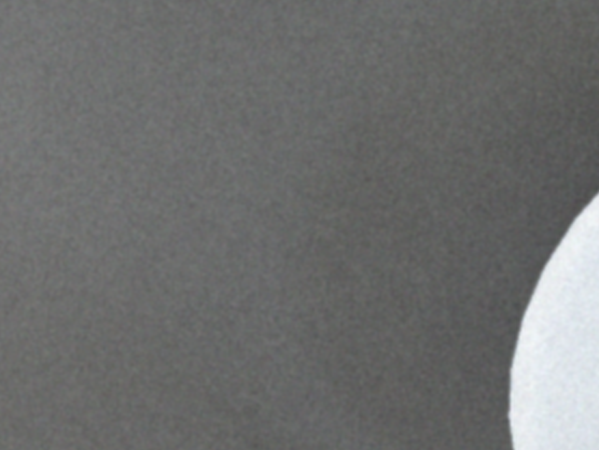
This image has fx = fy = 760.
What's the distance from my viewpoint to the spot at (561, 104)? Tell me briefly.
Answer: Close to 0.136 metres.
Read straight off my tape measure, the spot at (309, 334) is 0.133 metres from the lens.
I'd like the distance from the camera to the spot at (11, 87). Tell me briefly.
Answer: Depth: 0.128 metres.
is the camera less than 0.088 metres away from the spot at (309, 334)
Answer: no
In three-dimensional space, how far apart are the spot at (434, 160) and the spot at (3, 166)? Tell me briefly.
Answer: 0.07 metres
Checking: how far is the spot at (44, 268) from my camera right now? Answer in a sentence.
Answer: The camera is 0.133 metres from the spot at (44, 268).
